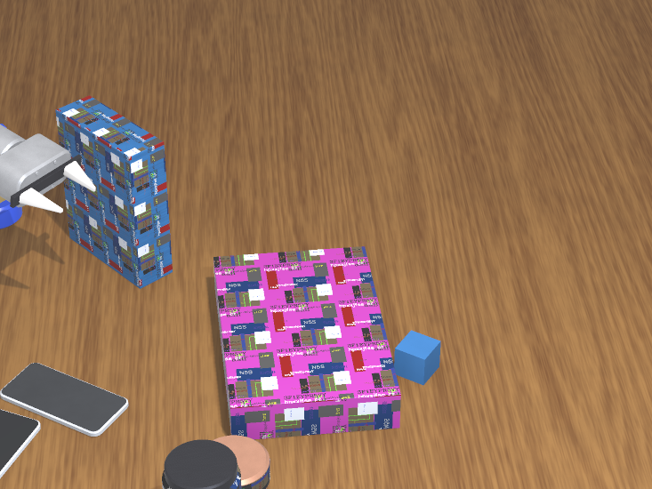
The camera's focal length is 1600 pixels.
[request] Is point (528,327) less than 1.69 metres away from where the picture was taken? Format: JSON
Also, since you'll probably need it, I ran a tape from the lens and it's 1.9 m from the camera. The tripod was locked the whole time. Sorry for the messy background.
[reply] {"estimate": false}
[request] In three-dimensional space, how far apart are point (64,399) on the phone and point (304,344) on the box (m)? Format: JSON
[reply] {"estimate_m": 0.27}
